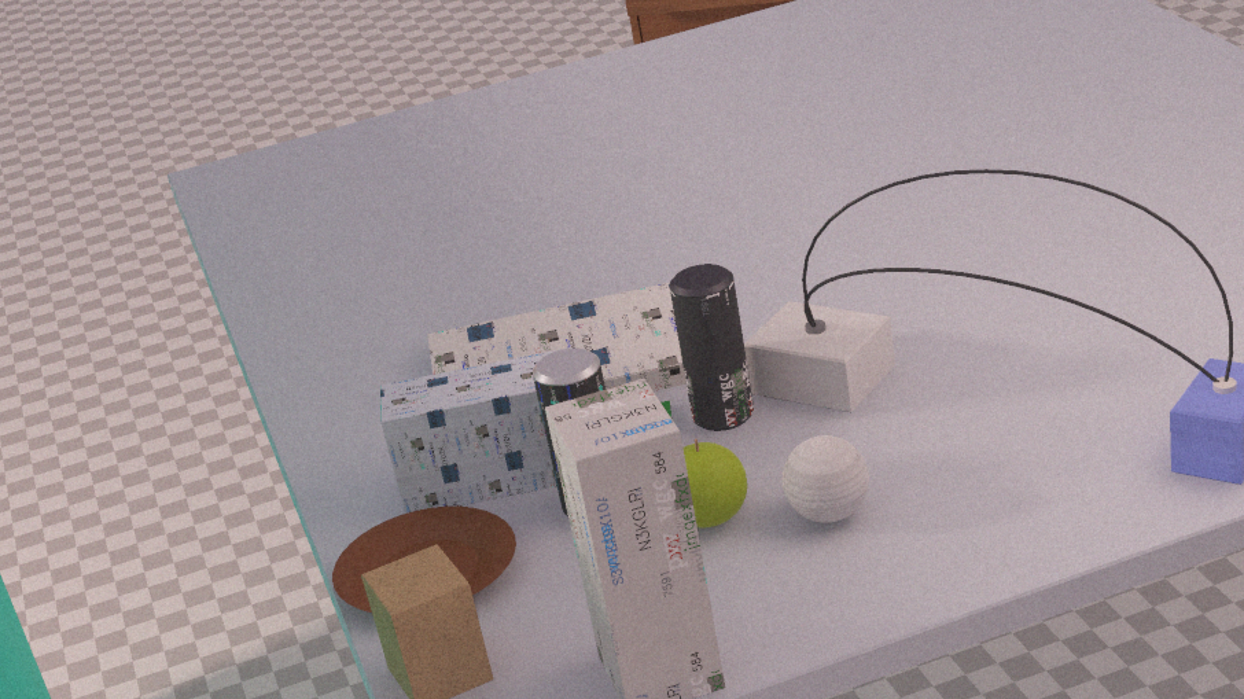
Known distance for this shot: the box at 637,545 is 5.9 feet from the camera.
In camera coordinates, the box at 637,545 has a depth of 5.9 feet.
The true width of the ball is 0.3 feet.
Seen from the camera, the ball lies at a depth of 6.7 feet.
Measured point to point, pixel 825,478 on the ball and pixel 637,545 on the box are 1.1 feet apart.
